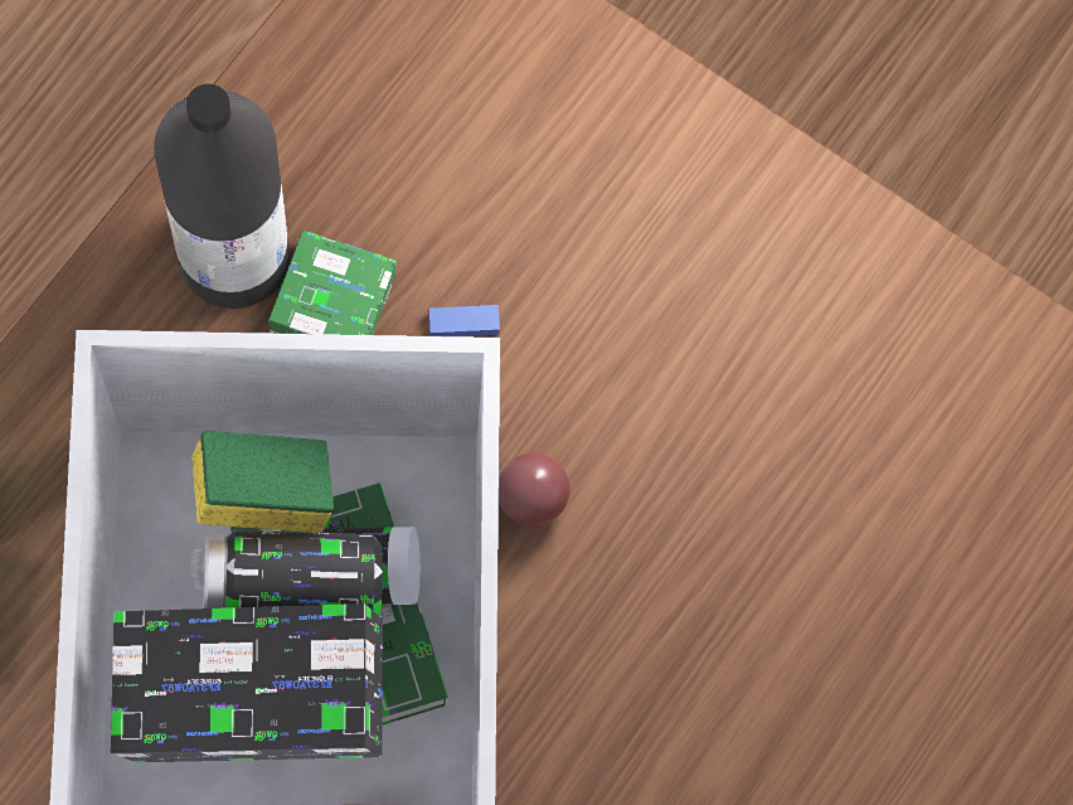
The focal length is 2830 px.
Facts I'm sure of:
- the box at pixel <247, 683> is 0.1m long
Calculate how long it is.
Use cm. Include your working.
Physical size ≈ 10.0 cm (your figure)
Answer: 10.0 cm
